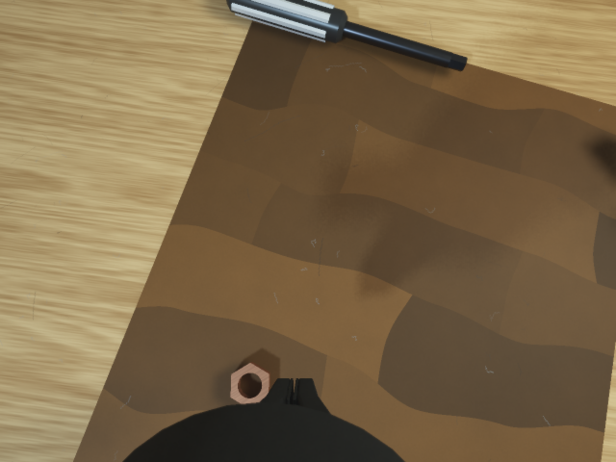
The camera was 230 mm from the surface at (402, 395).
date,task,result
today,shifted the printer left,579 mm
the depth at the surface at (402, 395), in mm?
230 mm

